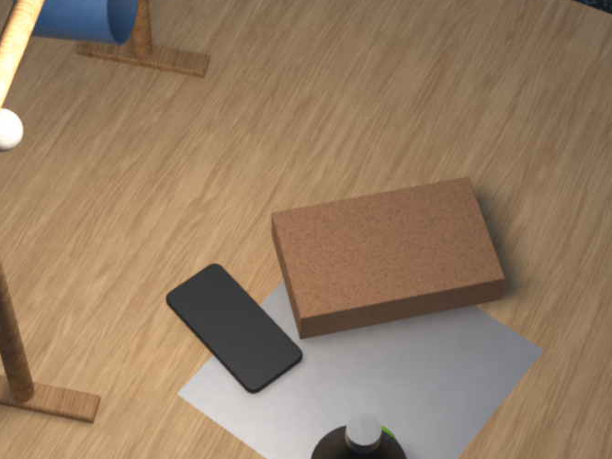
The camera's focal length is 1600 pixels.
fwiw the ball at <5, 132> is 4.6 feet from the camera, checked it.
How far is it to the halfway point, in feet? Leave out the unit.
2.3
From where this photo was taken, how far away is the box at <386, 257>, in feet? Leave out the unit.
5.7
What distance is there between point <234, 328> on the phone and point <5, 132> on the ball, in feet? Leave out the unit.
1.4
